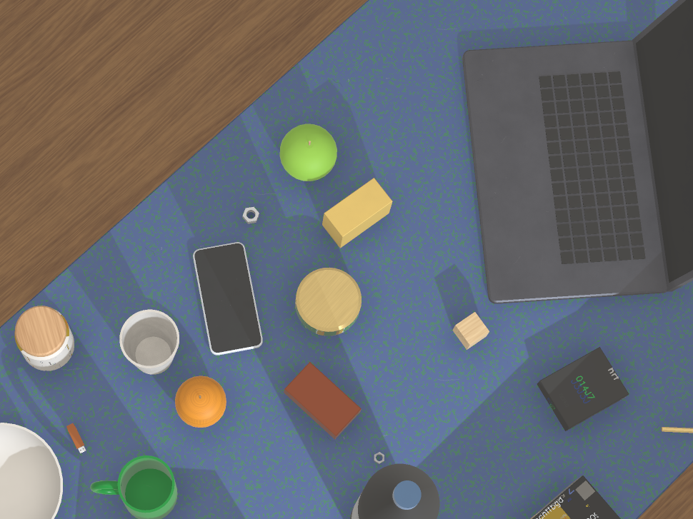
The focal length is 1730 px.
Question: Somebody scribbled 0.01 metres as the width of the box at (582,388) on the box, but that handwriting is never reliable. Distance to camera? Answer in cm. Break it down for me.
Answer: True span ≈ 9.4 cm
Endpoints: (551, 406), (614, 371)
Span in the image = √((614 − 551)² + (406 − 371)²) = 72 px
Distance from the camera = focal length × true span / span in the image = 1730 × 9.4 / 72 = 225.9 cm
